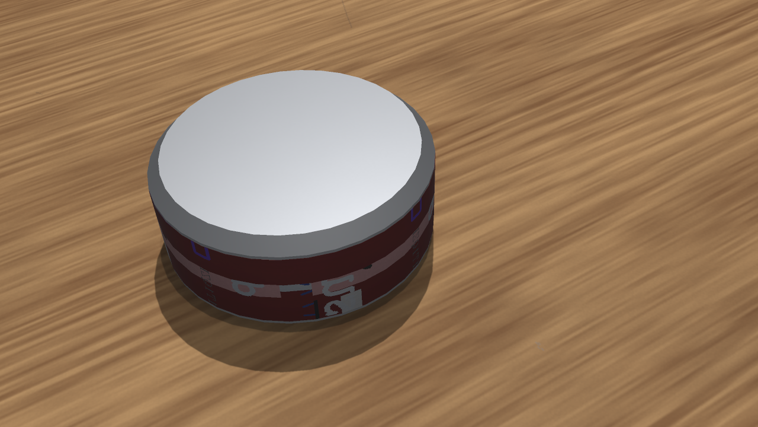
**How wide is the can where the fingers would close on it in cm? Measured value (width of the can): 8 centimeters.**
8 centimeters wide.

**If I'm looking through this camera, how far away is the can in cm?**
21.8 centimeters from the camera.

